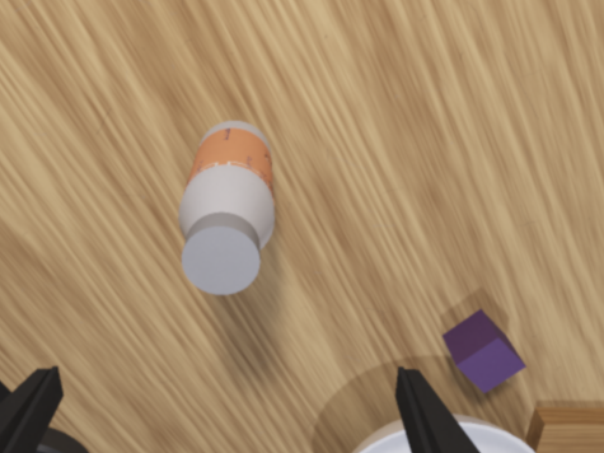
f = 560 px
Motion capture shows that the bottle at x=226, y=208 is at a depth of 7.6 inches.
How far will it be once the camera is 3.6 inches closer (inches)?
4 inches.
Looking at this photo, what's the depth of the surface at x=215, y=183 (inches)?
~8 inches.
